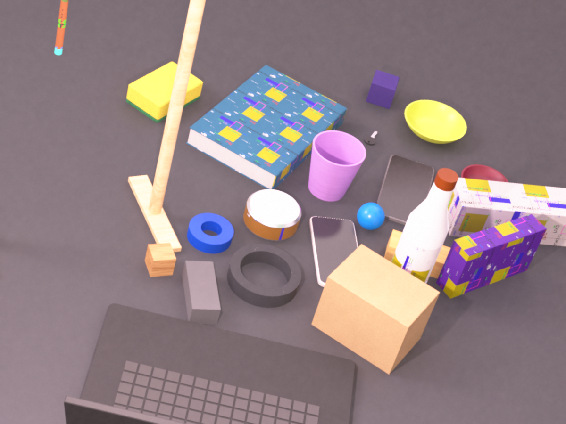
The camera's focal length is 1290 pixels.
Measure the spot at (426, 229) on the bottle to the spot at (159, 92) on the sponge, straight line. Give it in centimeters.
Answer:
54 cm.
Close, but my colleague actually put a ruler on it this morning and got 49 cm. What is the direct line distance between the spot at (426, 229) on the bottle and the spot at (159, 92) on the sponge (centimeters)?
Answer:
49 cm.
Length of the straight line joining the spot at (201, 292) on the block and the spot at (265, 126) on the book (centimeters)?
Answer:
36 cm.
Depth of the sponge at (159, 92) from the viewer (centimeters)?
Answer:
190 cm.
